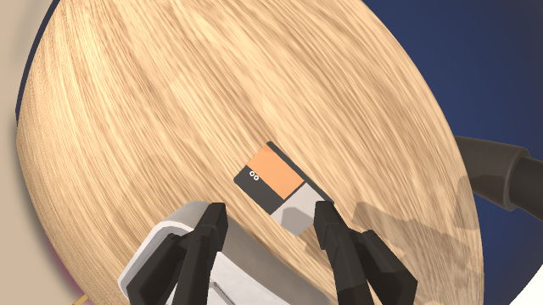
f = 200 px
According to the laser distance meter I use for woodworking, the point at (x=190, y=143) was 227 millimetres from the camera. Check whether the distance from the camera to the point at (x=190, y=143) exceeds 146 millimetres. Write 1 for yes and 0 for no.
1
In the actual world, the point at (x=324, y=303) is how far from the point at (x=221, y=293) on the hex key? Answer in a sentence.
The vector from the point at (x=221, y=293) on the hex key to the point at (x=324, y=303) has a length of 152 millimetres.
